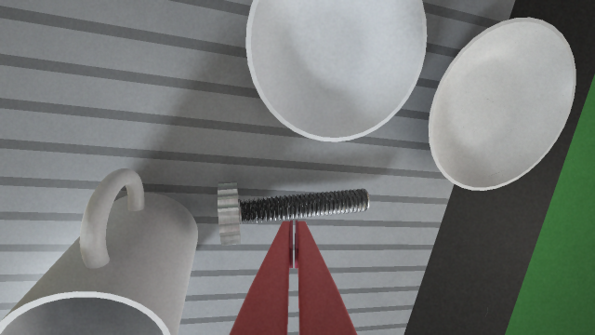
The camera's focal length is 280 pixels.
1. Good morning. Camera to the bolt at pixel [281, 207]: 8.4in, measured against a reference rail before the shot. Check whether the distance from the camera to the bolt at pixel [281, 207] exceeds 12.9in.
No.
